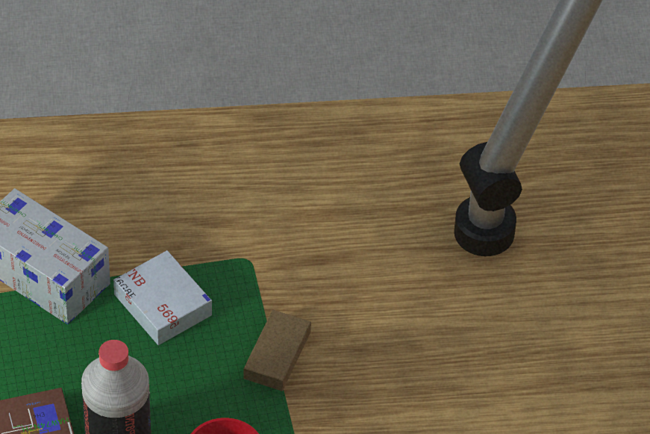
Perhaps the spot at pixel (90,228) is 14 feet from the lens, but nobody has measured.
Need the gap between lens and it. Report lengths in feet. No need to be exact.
10 feet
